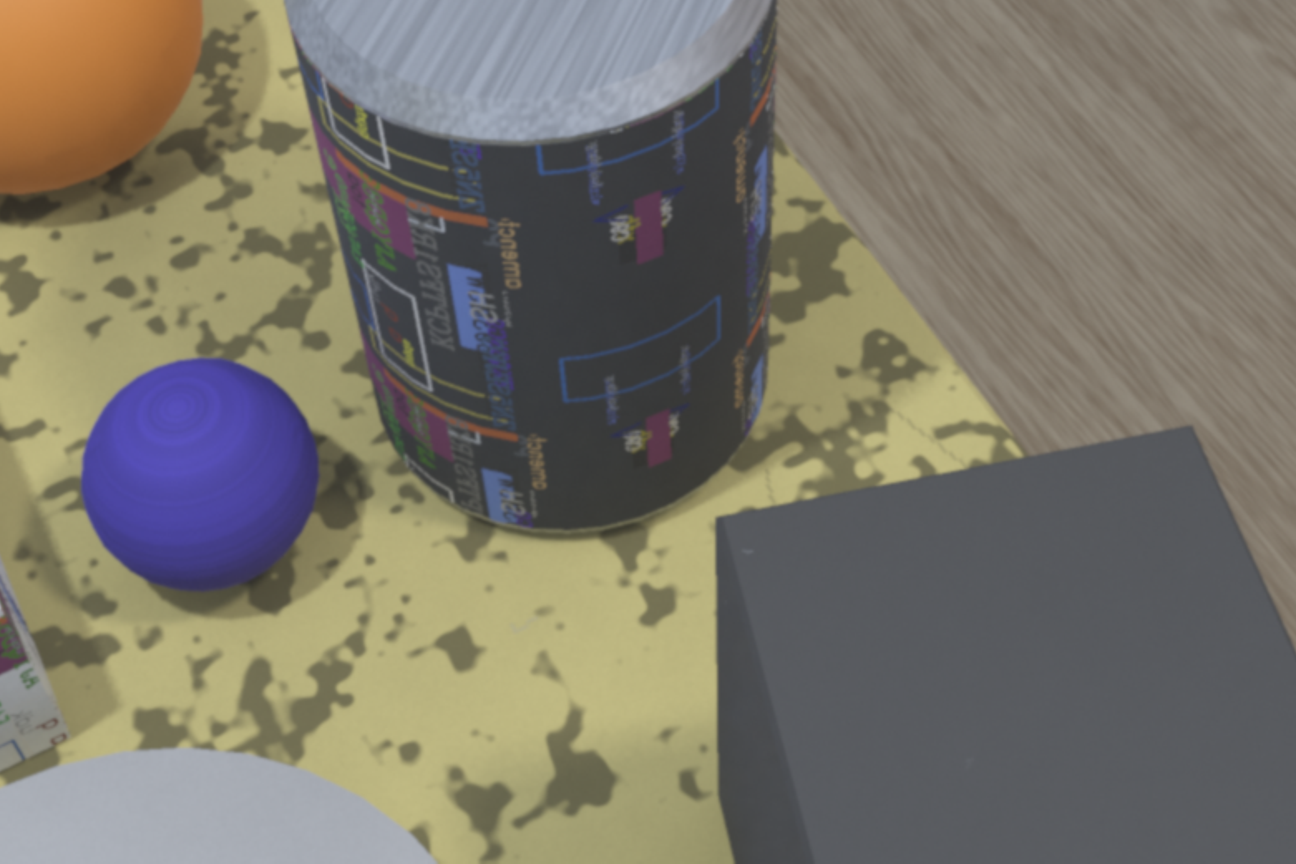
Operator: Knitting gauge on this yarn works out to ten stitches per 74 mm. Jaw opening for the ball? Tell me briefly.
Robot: I'd estimate 38 mm.
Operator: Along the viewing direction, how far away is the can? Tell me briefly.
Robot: Its depth is about 280 mm.
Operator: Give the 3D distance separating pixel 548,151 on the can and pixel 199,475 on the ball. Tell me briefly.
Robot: I'd say 91 mm.
